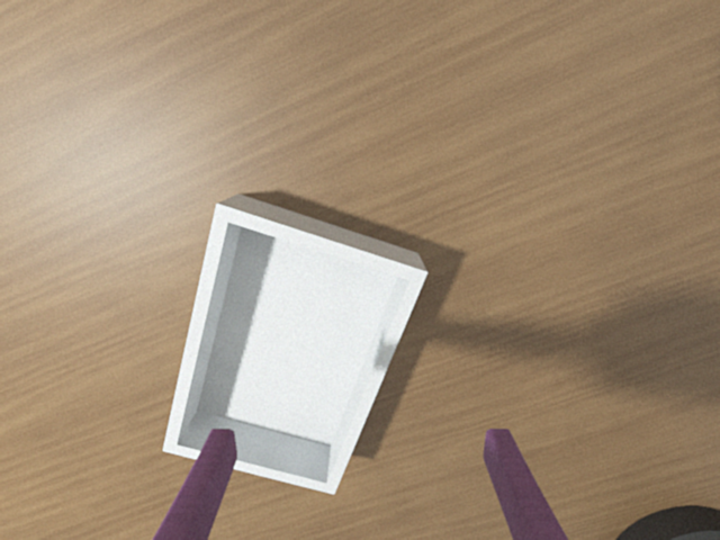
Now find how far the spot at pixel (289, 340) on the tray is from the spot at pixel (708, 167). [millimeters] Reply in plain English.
I'd say 219 mm.
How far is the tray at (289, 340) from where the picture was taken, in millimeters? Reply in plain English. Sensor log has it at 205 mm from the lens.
205 mm, going by the figure you gave.
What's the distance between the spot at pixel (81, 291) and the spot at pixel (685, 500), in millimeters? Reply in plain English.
It comes to 381 mm.
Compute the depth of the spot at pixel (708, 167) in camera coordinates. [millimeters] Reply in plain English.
Depth: 179 mm.
